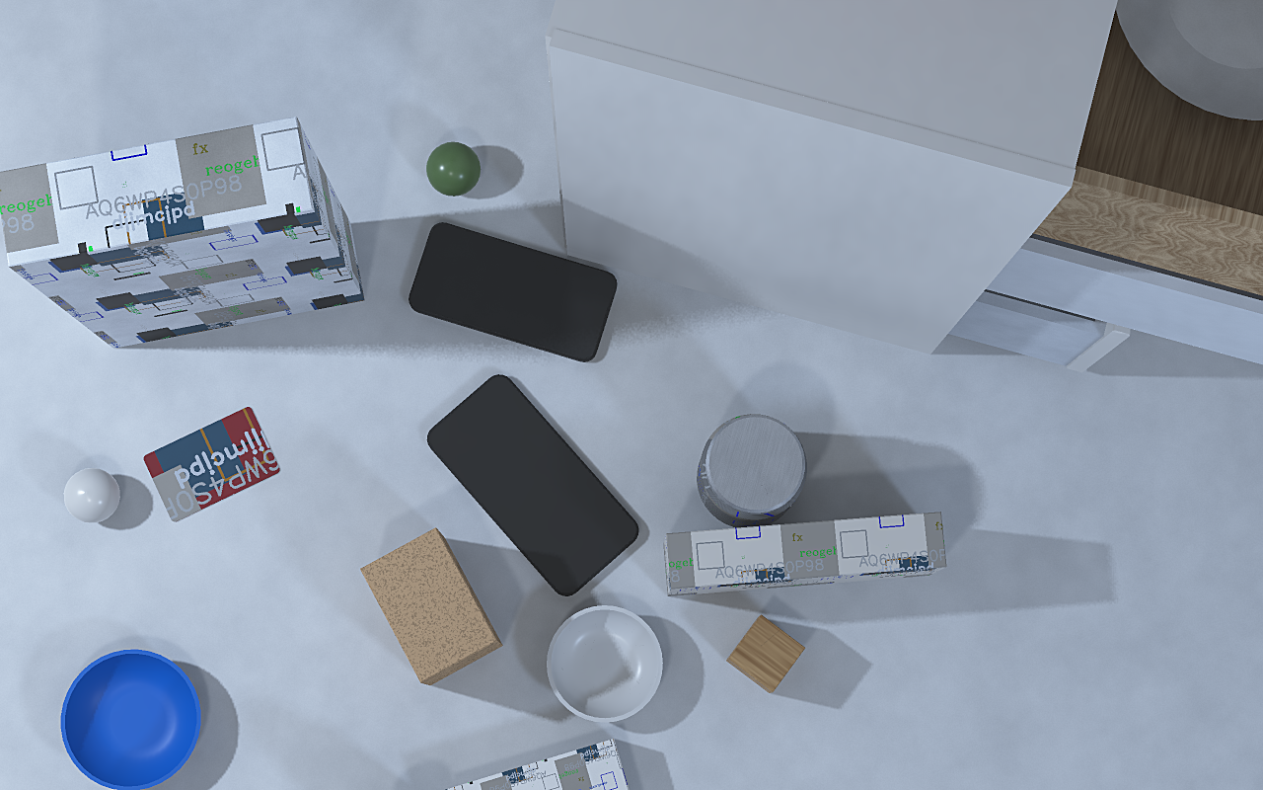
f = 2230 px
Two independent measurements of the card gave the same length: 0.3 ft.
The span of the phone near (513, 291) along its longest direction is 0.5 ft.
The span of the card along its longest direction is 0.3 ft.
